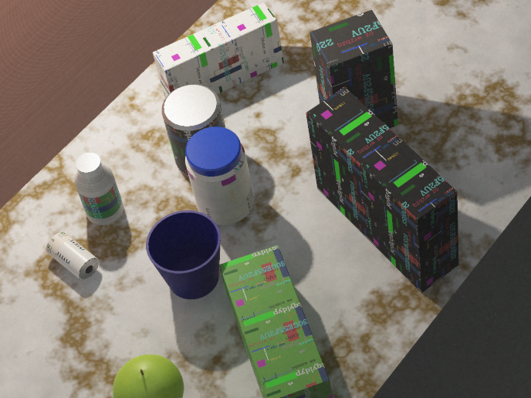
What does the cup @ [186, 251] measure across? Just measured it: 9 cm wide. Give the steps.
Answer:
True size = 9.0 cm, as given
So the width is 9.0 cm.
